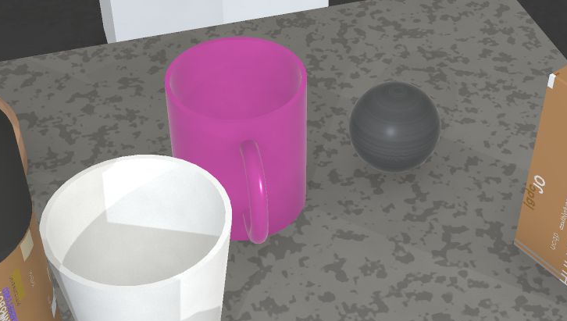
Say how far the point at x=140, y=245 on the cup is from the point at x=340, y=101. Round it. 9 inches
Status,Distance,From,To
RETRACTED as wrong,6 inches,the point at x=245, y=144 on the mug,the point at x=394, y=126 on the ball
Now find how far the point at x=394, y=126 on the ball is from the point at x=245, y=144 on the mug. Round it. 4 inches
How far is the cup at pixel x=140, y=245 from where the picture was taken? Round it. 20 inches
